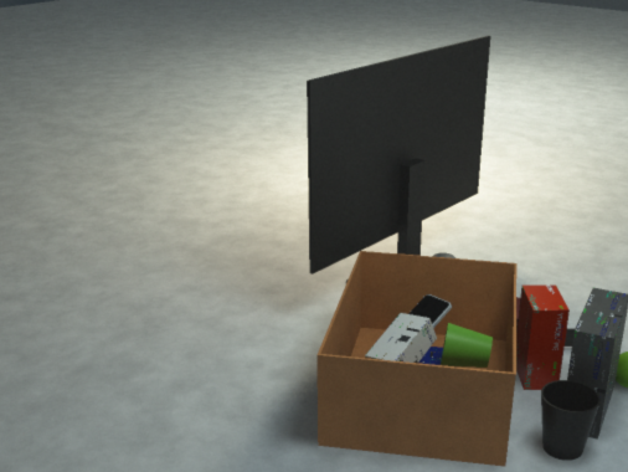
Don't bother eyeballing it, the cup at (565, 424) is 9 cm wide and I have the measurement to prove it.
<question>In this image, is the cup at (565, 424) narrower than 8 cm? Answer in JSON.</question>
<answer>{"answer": false}</answer>
